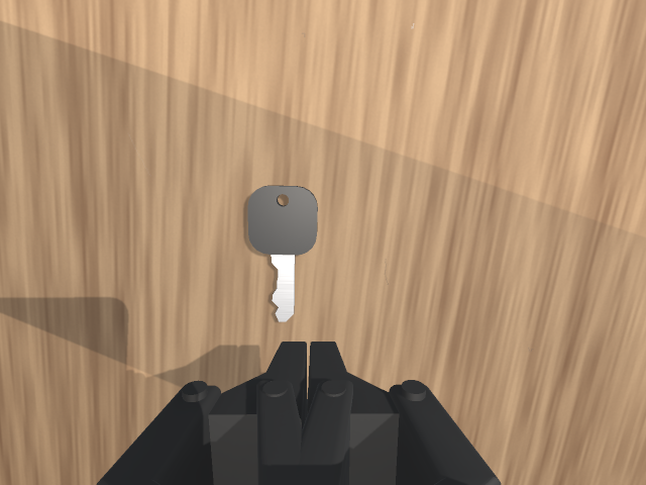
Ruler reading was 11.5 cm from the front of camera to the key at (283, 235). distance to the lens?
11.5 cm

